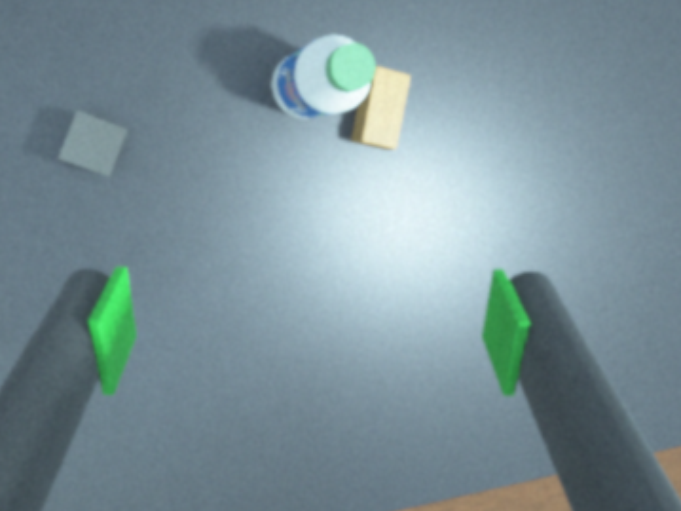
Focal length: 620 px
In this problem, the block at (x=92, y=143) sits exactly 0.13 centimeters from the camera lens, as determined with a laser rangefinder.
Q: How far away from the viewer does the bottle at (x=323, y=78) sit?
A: 39.4 centimeters
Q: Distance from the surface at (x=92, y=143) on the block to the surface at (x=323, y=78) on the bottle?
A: 16.2 centimeters
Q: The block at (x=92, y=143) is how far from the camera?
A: About 40.4 centimeters, going by the photo. Is 0.13 centimeters a typo?
